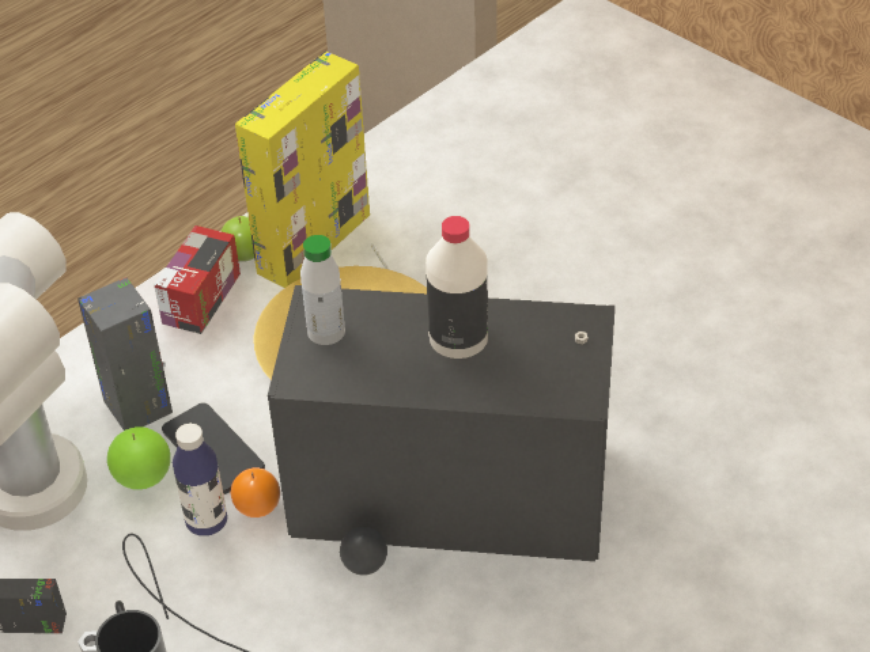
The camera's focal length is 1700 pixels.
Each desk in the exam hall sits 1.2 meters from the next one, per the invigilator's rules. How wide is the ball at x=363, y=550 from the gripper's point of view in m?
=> 0.05 meters
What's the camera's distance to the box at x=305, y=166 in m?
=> 2.26 meters
